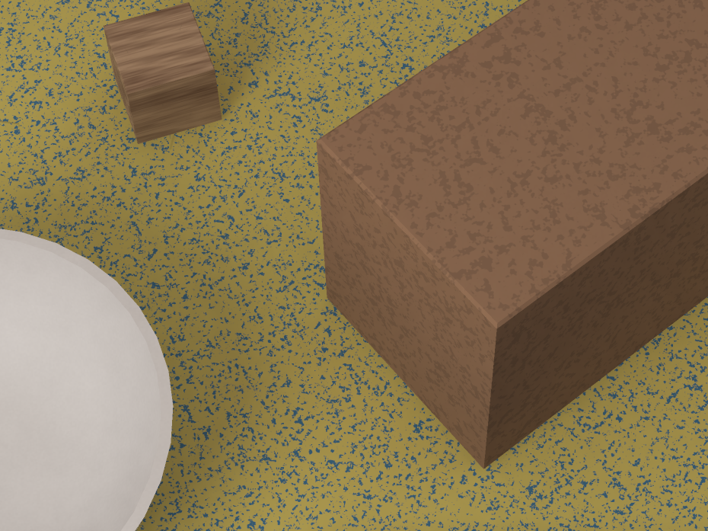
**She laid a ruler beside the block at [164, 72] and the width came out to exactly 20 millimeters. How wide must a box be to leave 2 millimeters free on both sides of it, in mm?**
24 millimeters

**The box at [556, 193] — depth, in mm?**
approx. 327 millimeters

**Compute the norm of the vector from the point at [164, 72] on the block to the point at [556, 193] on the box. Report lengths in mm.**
approx. 102 millimeters

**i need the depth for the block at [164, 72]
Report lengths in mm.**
approx. 388 millimeters

